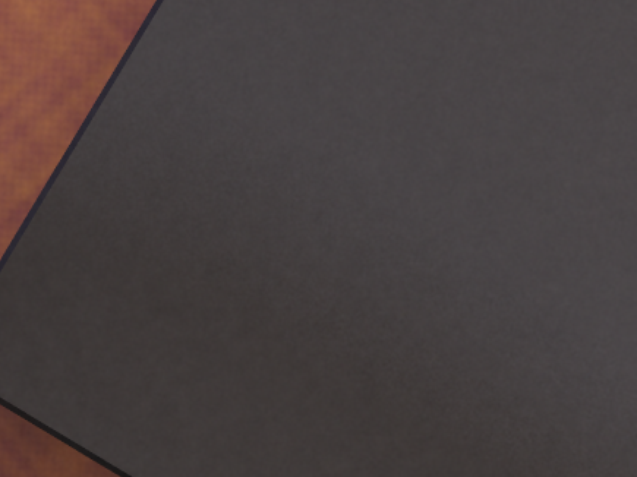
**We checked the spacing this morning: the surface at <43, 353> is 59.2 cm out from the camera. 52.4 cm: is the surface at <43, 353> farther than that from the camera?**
Yes

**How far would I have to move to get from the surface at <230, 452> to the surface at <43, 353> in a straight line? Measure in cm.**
3.2

